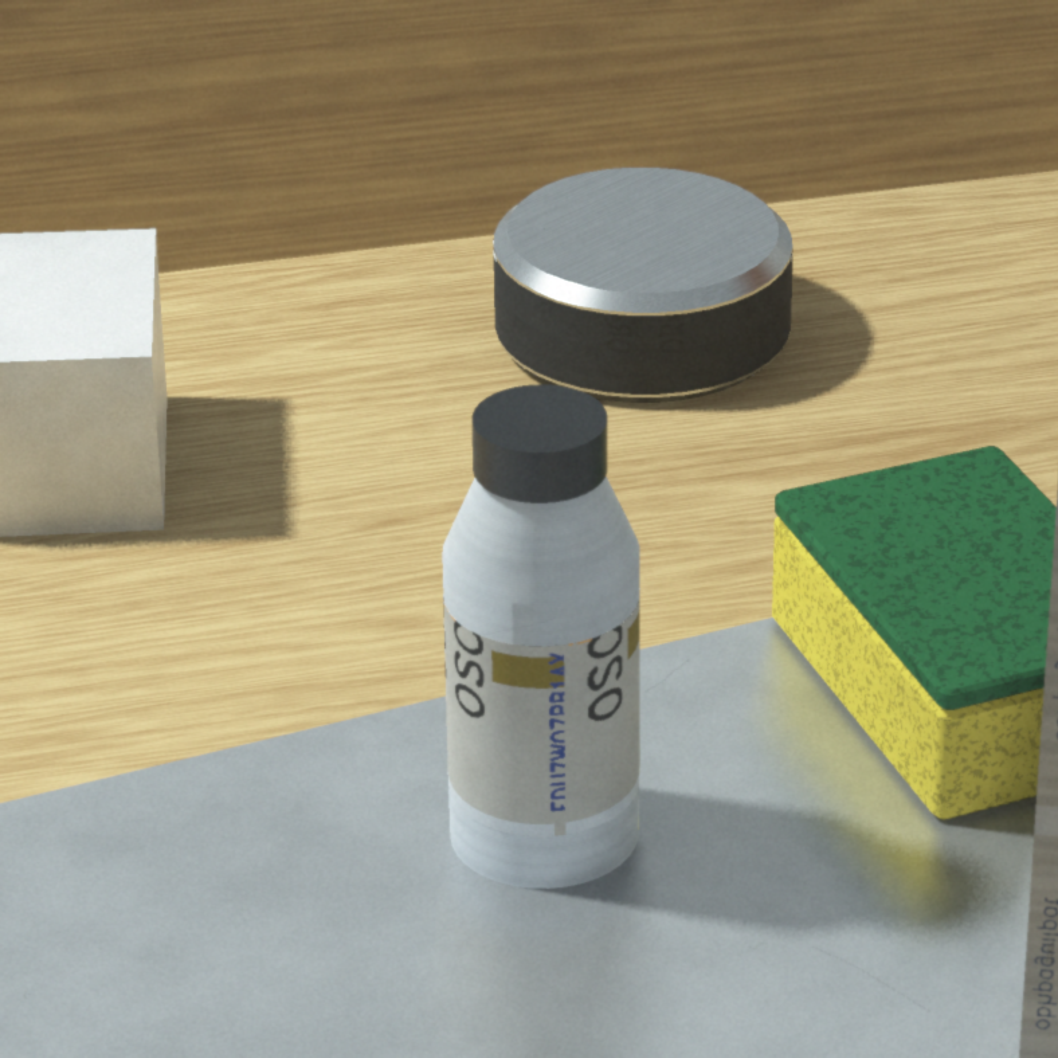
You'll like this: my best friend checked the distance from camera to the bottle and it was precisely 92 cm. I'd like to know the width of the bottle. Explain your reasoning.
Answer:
Depth = 92.0 cm, as given
Endpoints: (445, 636), (639, 636)
Span in the image = 639 - 445 = 194 px
Focal length: about 3960 px
True span = depth * span in the image / focal length = 92.0 * 194 / 3960 = 4.5 cm
